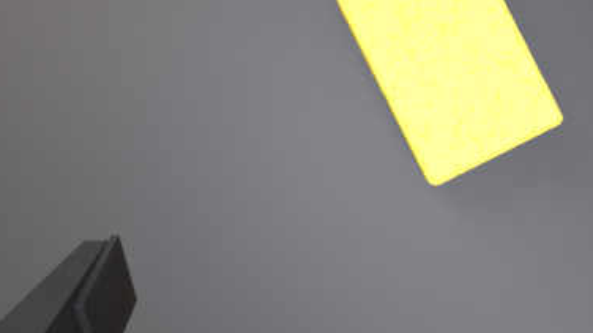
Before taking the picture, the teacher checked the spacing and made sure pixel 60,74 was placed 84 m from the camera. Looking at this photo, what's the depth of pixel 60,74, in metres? That 84 m doesn't fit this picture. I'd estimate 0.299 m.
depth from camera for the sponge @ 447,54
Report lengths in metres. 0.24 m
